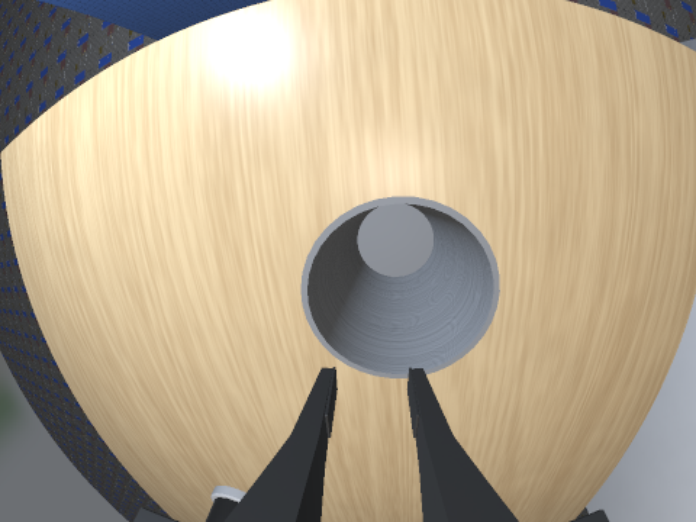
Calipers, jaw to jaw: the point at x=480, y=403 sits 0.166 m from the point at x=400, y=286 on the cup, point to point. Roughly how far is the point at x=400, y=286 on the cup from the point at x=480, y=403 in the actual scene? 0.166 m
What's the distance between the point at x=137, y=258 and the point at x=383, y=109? 0.266 m
